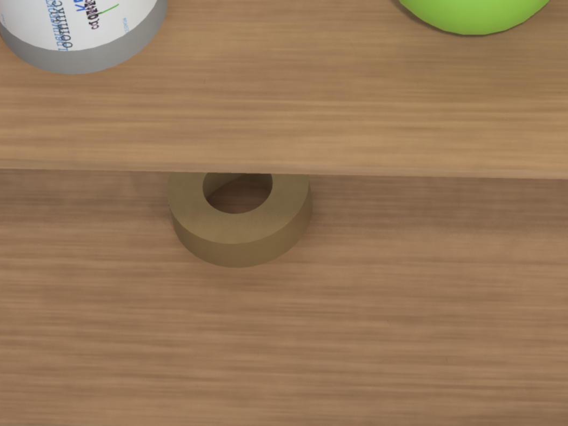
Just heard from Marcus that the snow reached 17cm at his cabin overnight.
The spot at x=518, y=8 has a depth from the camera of 116cm.
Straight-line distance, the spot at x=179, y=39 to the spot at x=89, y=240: 21cm.
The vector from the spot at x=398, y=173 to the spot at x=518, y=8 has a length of 8cm.
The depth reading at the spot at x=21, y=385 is 136cm.
